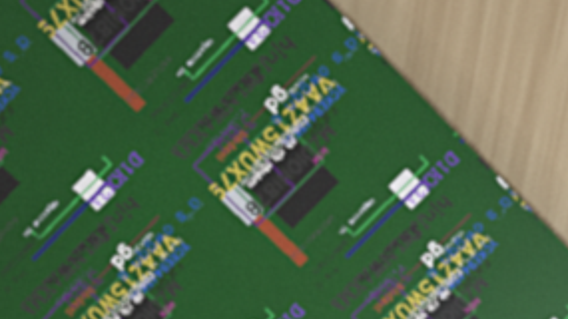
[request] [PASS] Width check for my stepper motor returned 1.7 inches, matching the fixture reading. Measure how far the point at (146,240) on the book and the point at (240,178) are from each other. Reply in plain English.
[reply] Straight-line distance, the point at (146,240) on the book to the point at (240,178): 1.1 inches.
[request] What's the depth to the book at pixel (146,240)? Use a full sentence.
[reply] The depth of the book at pixel (146,240) is 8.6 inches.
